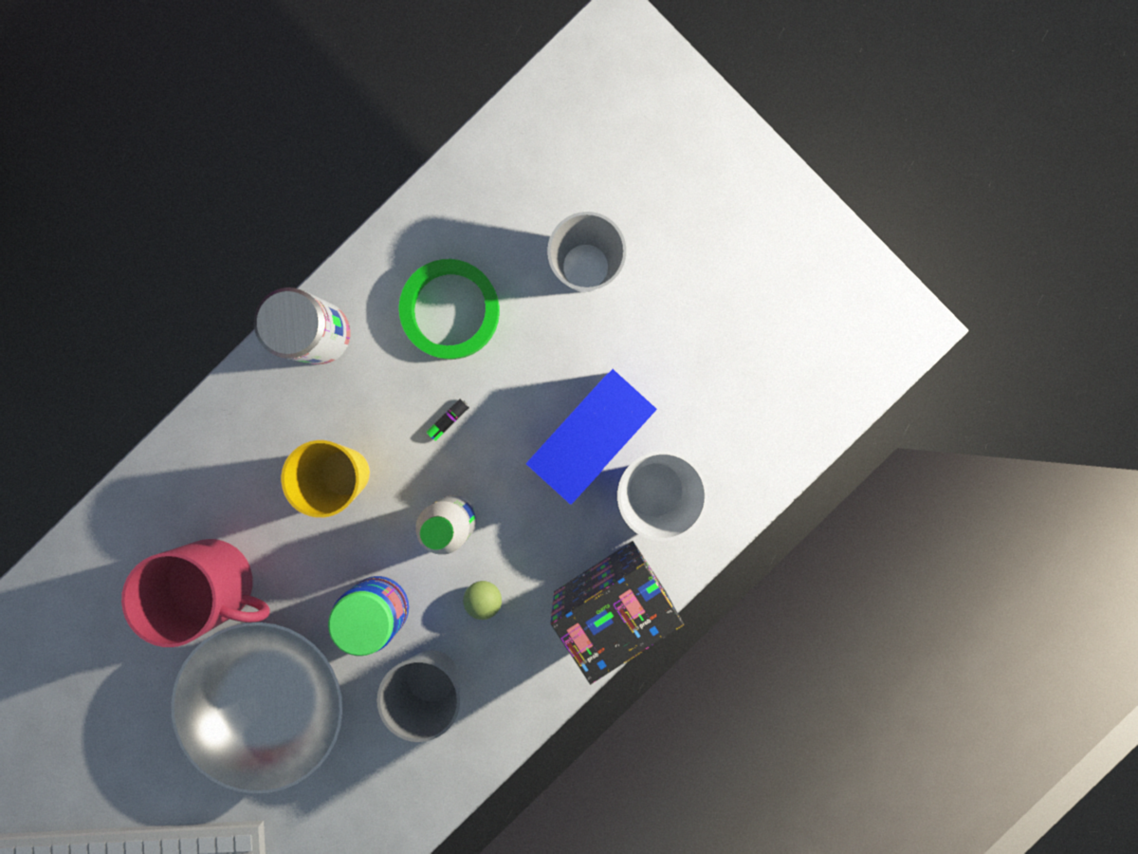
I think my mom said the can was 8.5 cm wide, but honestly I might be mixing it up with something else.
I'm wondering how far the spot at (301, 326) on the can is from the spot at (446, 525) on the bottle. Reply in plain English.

It comes to 22.9 cm.

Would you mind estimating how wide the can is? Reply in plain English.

It's about 6.3 cm across.

